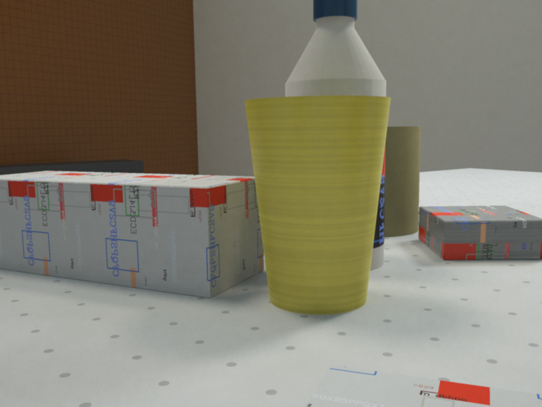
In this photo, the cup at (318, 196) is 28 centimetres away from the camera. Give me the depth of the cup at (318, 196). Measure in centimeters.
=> 28 cm
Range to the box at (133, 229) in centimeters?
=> 34.4 cm
